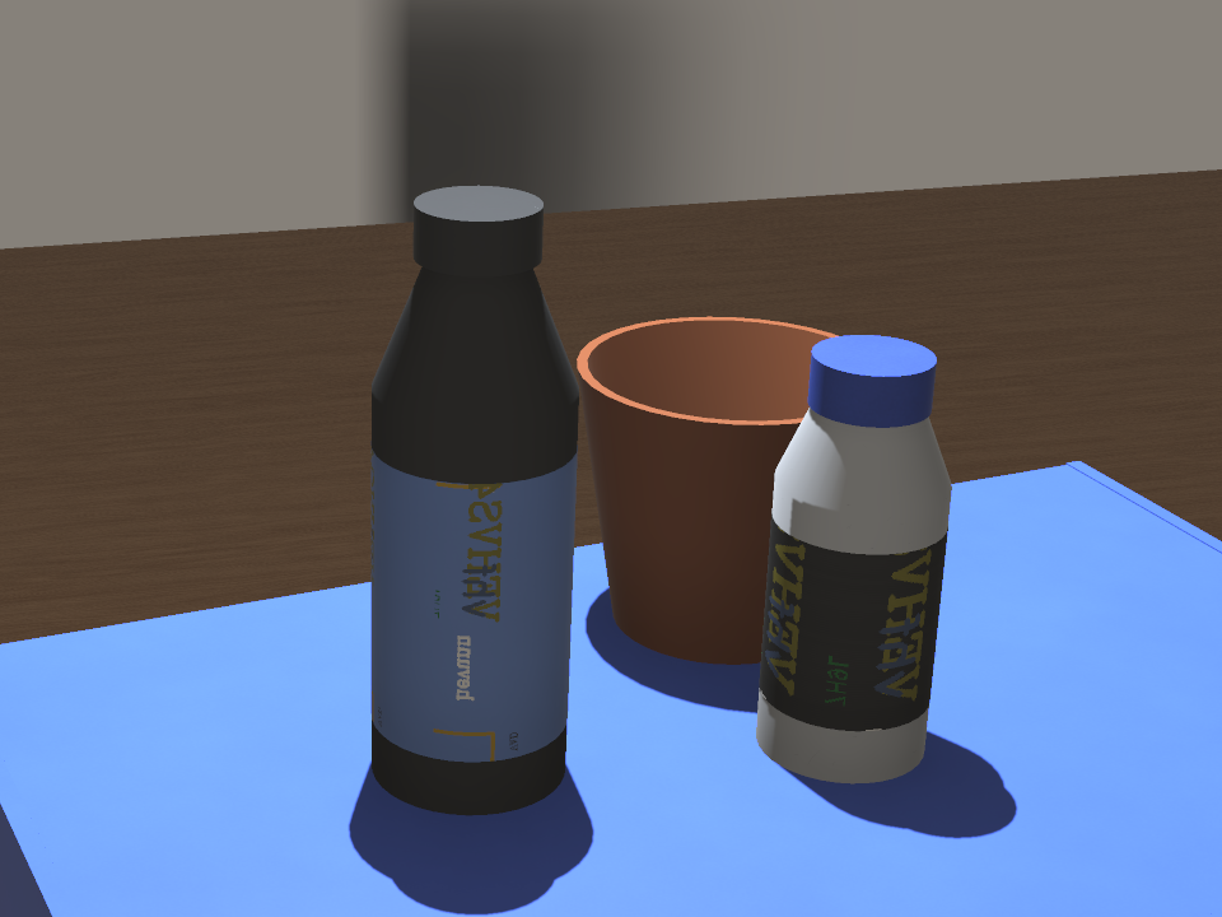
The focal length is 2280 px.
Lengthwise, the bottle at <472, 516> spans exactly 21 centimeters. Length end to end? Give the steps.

Physical size ≈ 21.0 cm, as given
Answer: 21.0 cm
